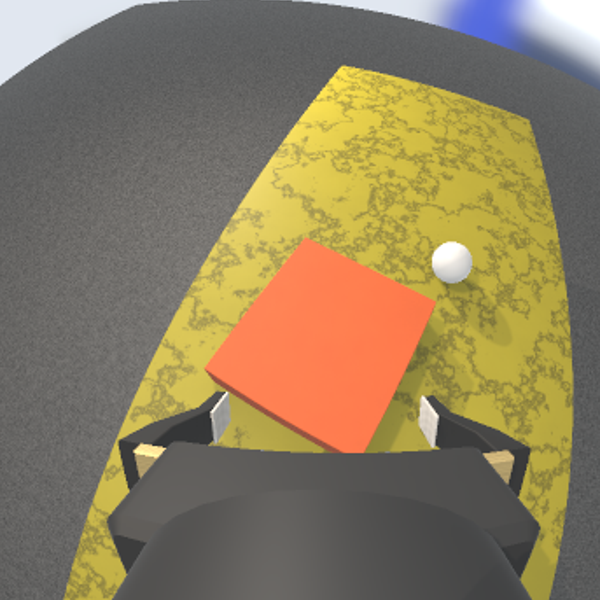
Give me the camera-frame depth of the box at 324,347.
Around 14.8 inches.
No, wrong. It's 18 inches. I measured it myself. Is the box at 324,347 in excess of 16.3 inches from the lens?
Yep.
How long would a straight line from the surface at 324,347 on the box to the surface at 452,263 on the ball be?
Around 9.7 inches.
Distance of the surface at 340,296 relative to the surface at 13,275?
Around 77.1 inches.
